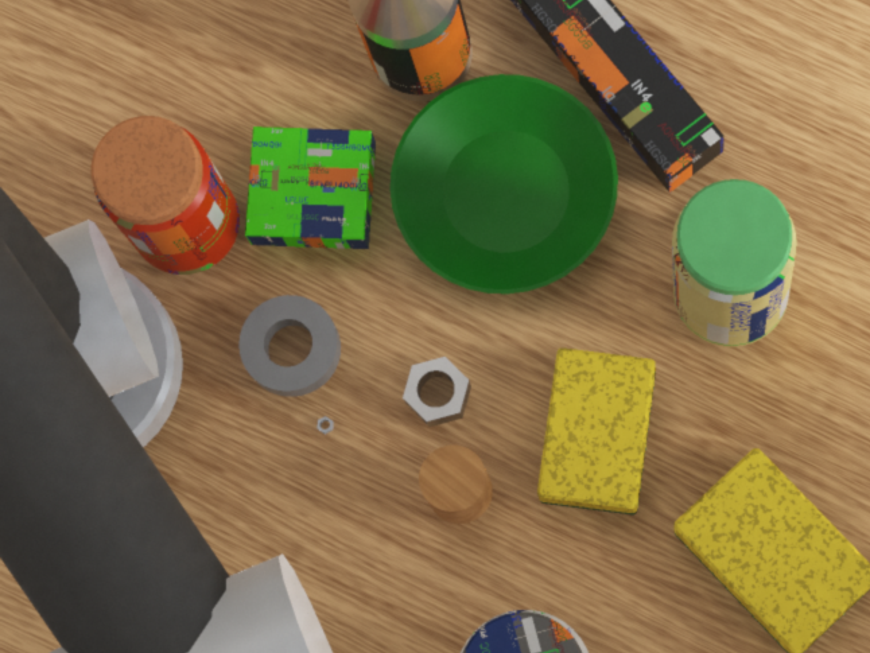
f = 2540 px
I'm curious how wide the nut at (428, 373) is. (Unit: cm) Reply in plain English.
Somewhere near 4cm.
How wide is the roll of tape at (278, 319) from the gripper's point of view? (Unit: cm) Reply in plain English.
That'd be about 6cm.
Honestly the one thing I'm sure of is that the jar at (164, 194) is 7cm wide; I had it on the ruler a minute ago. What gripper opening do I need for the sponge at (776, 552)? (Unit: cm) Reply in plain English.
8cm wide.
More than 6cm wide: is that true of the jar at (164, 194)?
Yes
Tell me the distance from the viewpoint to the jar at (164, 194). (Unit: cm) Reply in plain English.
157cm.
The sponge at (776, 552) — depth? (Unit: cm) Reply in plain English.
The depth is 161cm.
